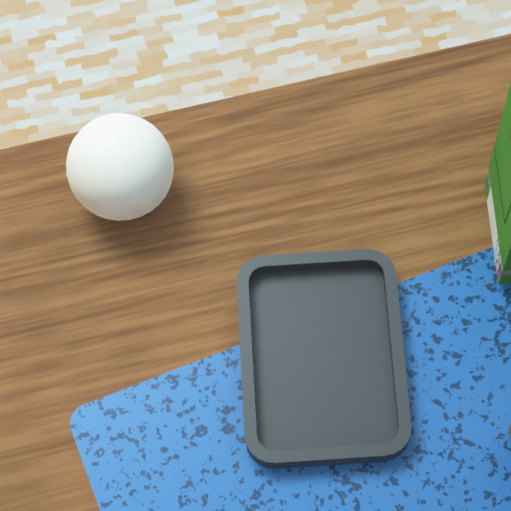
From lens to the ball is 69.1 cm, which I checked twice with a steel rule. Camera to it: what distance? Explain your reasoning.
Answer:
Distance from the camera = 69.1 cm, as given
Answer: 69.1 cm
